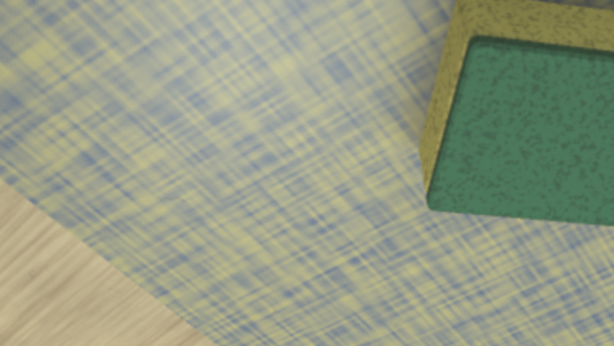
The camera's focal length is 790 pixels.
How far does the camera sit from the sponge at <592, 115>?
~0.23 m
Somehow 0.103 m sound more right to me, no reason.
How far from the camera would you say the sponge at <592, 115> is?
~0.23 m
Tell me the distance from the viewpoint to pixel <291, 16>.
~0.248 m
